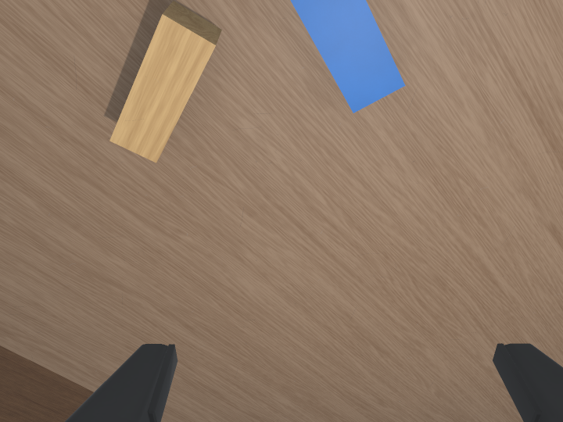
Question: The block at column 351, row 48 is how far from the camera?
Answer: That's 13.8 inches.

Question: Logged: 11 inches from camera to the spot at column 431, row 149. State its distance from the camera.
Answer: According to the information above, 11 inches.

